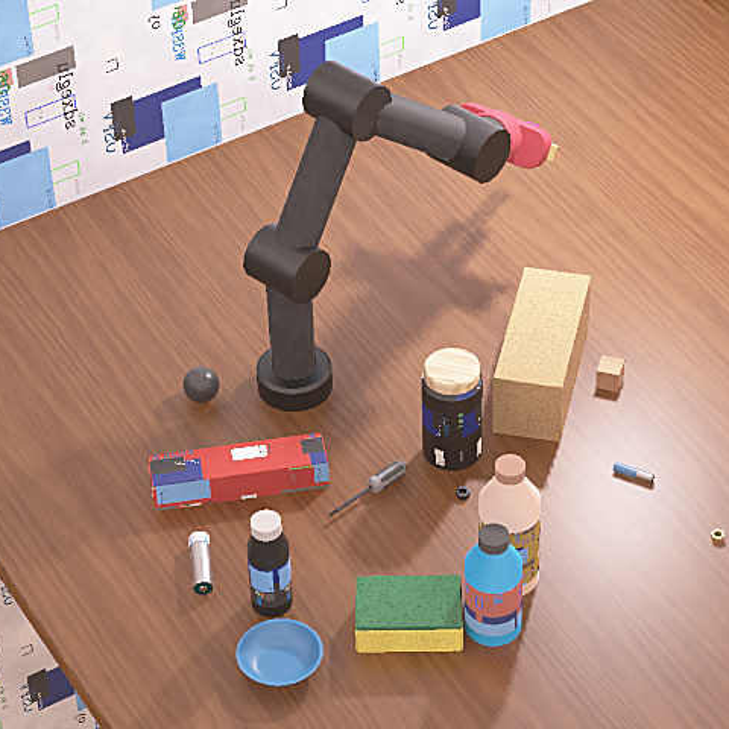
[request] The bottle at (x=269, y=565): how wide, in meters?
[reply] 0.04 m
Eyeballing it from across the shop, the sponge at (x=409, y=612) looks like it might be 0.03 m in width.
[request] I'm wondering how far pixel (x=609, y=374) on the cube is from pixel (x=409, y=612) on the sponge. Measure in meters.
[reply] 0.41 m
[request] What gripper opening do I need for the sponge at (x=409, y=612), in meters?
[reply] 0.1 m
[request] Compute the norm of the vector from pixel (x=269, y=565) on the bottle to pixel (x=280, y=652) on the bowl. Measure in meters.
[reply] 0.09 m
